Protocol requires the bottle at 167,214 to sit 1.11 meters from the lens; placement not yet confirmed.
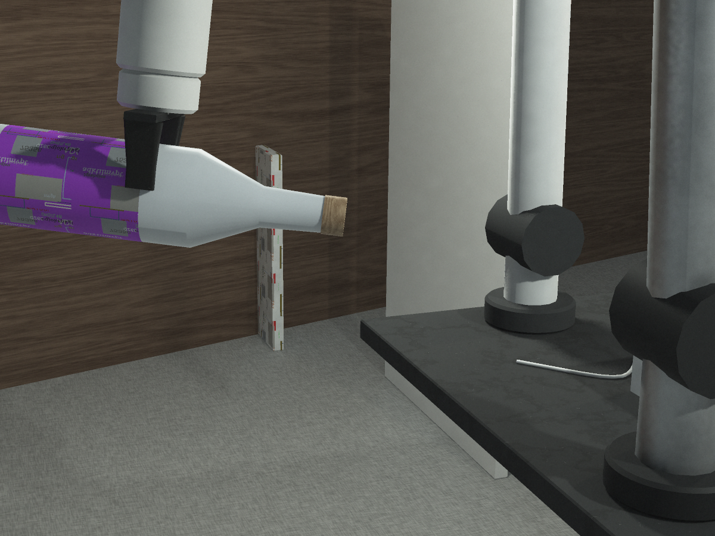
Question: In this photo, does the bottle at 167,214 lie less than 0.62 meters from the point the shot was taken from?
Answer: No

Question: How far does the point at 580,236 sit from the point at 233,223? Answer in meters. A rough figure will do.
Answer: Approximately 0.79 meters.

